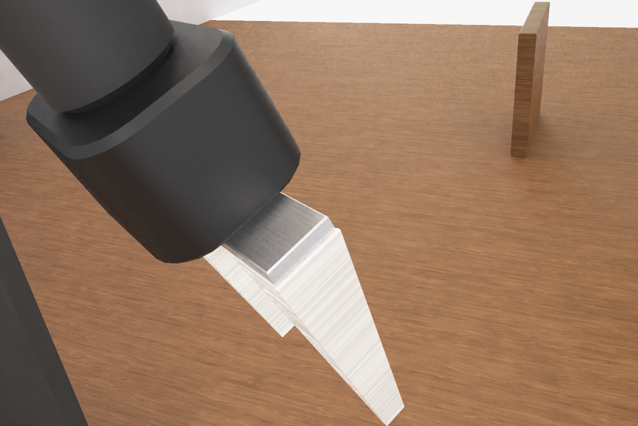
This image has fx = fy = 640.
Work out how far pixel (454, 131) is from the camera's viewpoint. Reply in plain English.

Maybe 286.5 centimetres.

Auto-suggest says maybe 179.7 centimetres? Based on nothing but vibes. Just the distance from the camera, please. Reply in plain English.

Somewhere near 286.5 centimetres.

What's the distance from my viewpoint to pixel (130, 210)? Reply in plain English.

Maybe 17.6 centimetres.

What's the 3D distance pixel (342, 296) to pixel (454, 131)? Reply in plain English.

Straight line: 276.3 centimetres.

